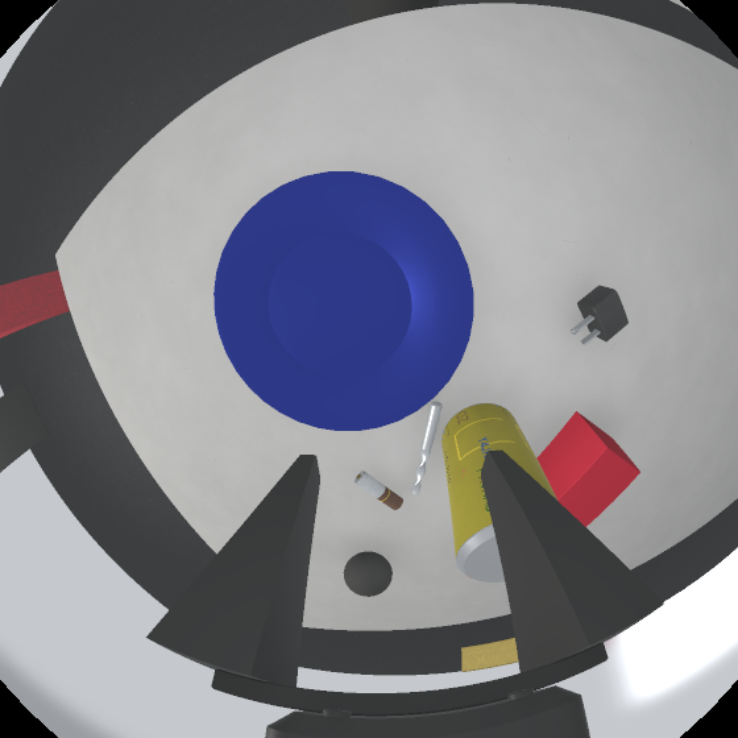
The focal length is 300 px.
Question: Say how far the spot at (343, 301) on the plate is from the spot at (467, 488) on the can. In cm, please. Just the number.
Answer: 14.6

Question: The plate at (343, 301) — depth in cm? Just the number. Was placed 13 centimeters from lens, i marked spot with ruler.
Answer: 13

